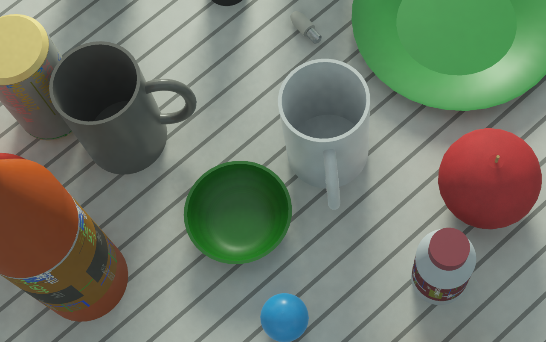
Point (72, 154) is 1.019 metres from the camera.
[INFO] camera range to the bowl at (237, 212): 0.971 metres
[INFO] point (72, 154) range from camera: 1.019 metres
